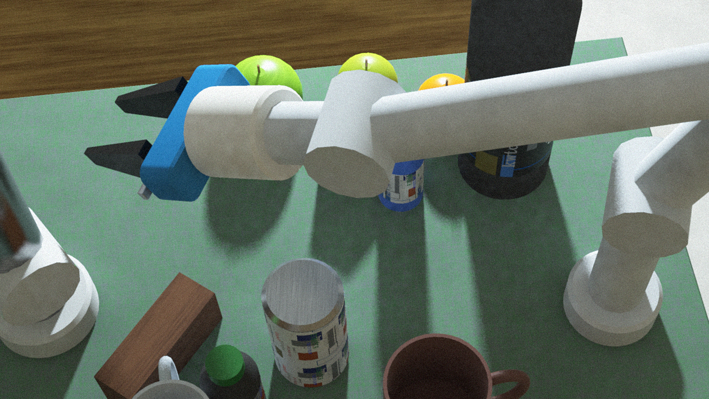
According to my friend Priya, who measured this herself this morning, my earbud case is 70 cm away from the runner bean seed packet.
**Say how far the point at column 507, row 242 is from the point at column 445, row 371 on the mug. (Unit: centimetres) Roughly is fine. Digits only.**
16

